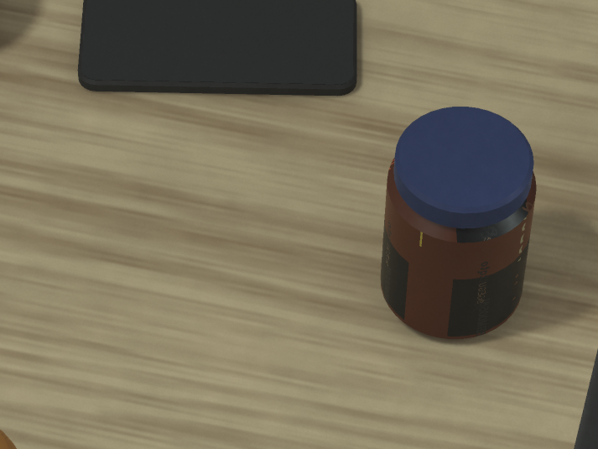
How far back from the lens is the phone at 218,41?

Around 136.6 cm

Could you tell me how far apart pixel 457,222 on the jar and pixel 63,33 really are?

Around 29.1 cm

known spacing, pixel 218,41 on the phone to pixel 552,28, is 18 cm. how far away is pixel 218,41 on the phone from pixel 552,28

18 cm

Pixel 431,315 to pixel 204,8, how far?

Around 24.1 cm

